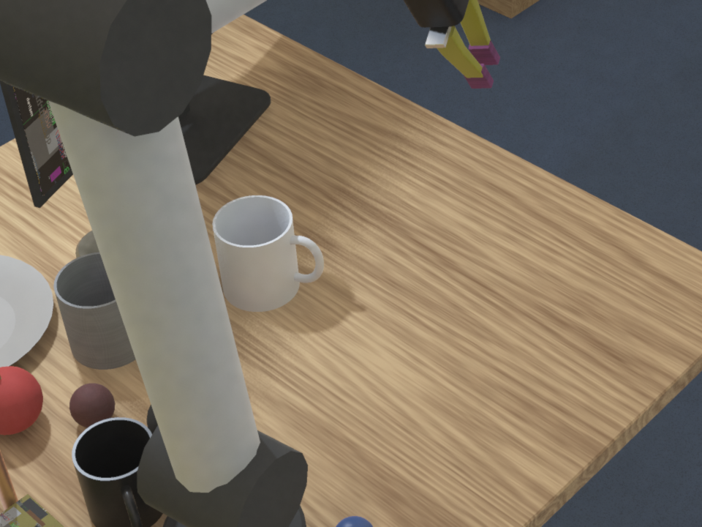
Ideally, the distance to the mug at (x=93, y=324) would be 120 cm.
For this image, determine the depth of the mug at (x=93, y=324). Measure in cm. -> 147.5
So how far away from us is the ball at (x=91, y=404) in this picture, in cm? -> 142.8
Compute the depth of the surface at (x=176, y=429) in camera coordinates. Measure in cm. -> 113.8
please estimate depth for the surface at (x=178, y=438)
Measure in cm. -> 114.8
